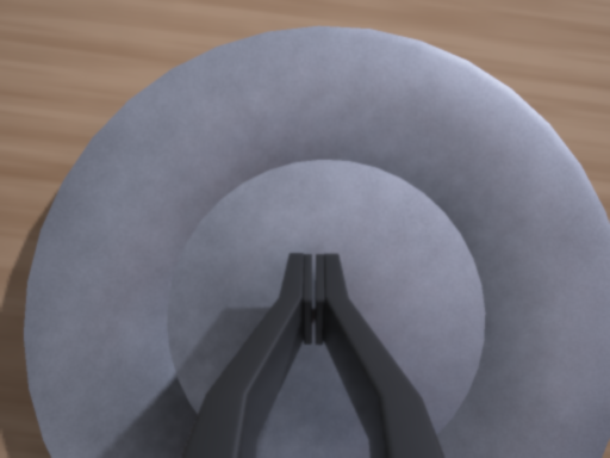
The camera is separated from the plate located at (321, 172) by 0.143 m.
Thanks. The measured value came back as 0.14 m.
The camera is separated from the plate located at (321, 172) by 0.14 m.
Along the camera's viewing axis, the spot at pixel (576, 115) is 0.146 m out.
